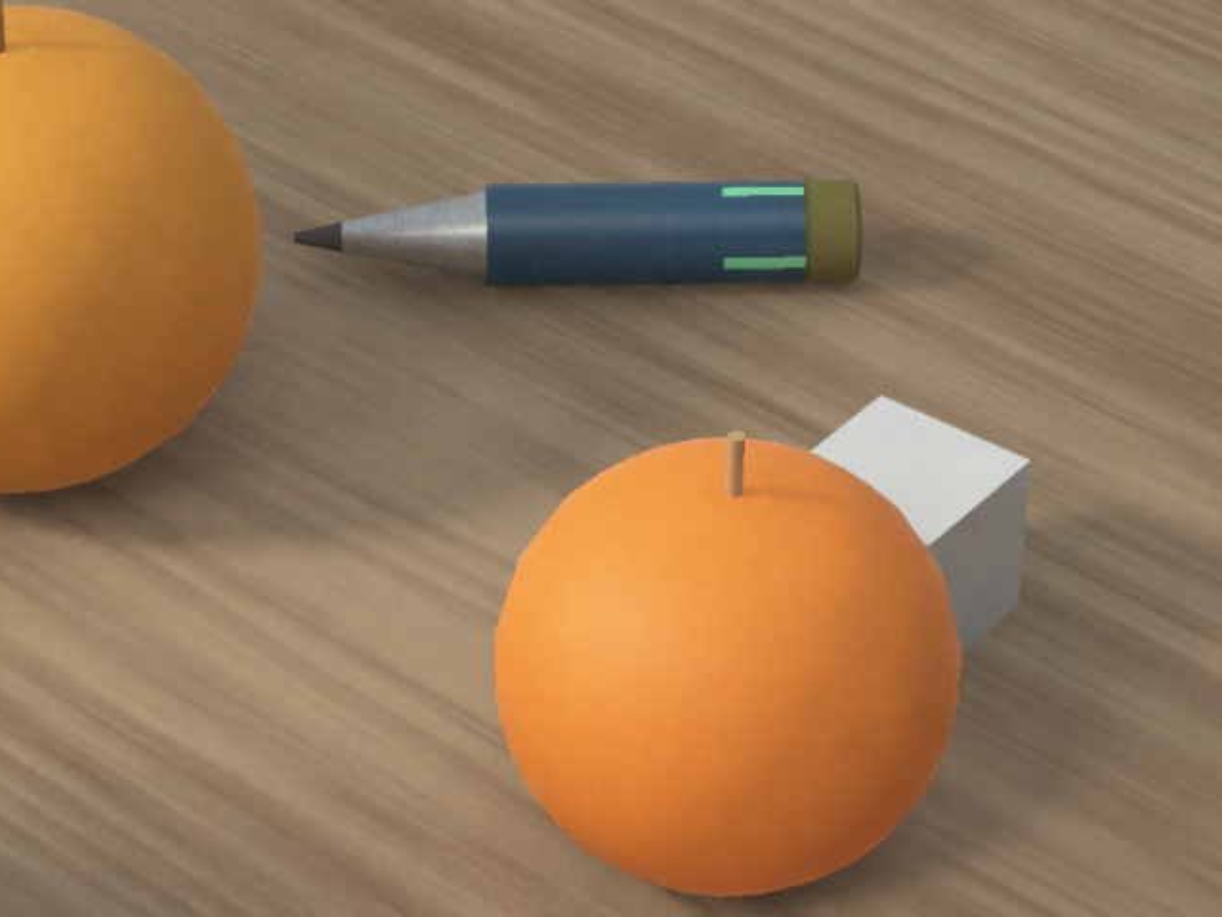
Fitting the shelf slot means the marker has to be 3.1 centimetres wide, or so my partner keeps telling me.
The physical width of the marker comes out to 1.8 centimetres.
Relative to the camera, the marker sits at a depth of 84.1 centimetres.
